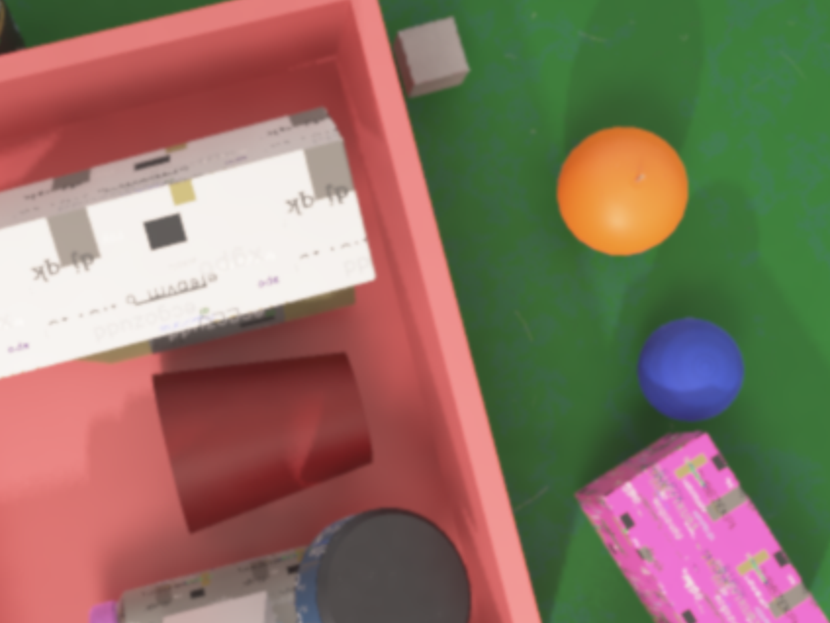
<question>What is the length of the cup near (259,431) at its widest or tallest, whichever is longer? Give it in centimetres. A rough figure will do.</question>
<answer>Maybe 10 cm.</answer>
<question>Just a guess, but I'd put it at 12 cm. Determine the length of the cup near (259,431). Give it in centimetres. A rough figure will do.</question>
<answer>That's around 10 cm.</answer>
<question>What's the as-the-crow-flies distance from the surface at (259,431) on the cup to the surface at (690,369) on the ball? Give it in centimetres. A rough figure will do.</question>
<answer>The distance is about 24 cm.</answer>
